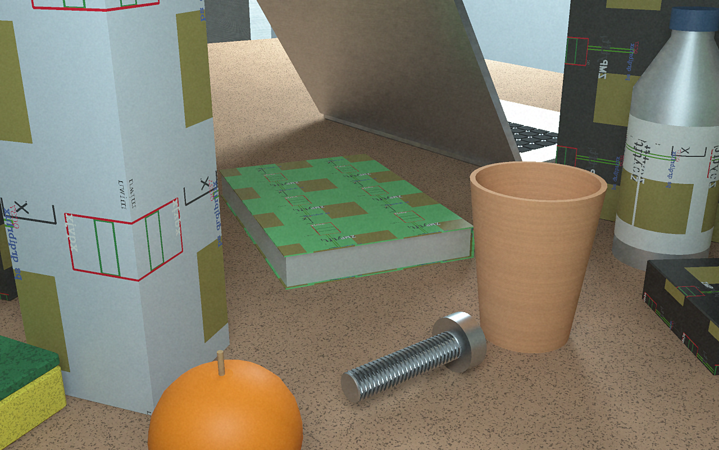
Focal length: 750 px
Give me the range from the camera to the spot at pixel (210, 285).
Roughly 15.6 in.
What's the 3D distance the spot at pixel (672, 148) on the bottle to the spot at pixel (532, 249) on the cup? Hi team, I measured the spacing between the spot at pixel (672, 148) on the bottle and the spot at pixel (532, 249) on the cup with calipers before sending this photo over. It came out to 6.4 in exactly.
6.4 in.
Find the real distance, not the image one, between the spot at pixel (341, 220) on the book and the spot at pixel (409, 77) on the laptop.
Roughly 9.6 in.
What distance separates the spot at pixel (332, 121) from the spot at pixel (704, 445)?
Roughly 26.5 in.
